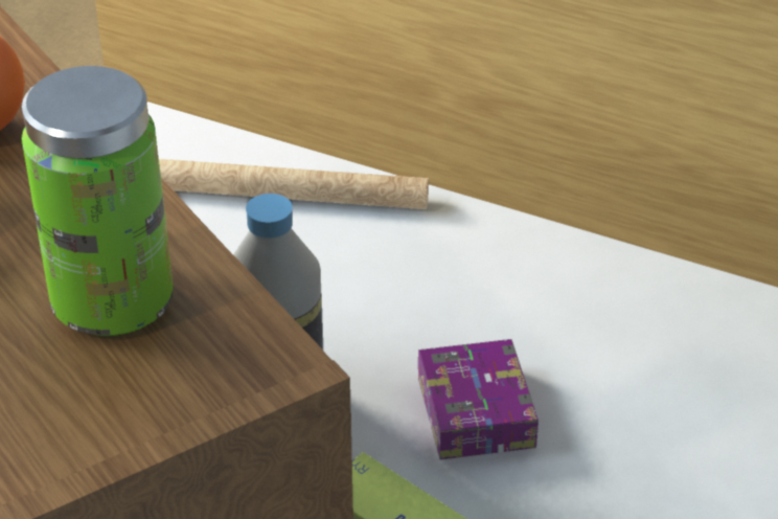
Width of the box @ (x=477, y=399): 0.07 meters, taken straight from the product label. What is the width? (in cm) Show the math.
Actual span ≈ 7.0 cm (given)
Answer: 7.0 cm
